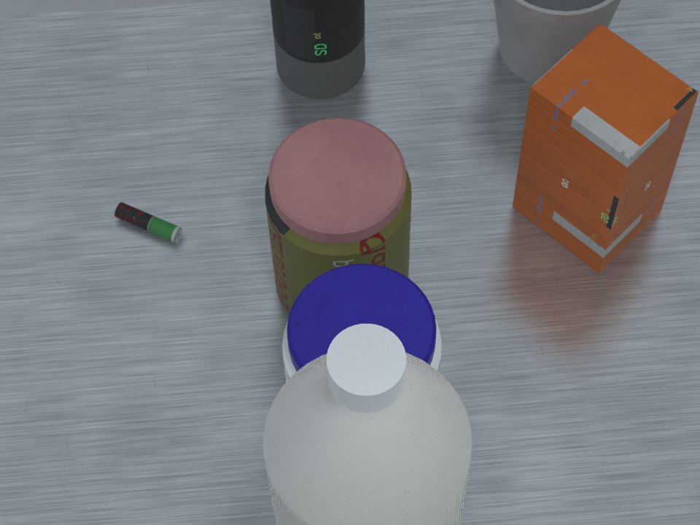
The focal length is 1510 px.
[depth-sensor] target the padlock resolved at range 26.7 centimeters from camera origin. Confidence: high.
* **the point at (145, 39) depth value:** 103.2 centimeters
